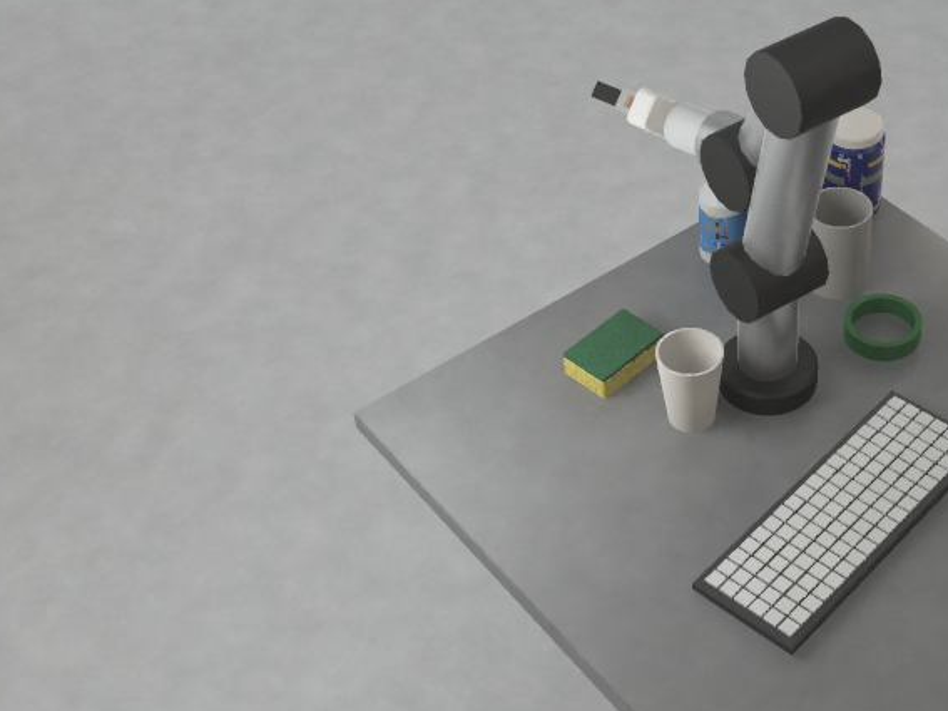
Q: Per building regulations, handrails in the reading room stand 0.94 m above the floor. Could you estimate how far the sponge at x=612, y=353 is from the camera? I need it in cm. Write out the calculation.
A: Real size ~ 11.2 cm
Edge pixels: (577, 381), (649, 324)
Size in pixels = sqrt((649 - 577)**2 + (381 - 324)**2) = 92 px
Focal length ~ 1660 px
Depth = focal length * real size / size in pixels = 1660 * 11.2 / 92 = 202.1 cm
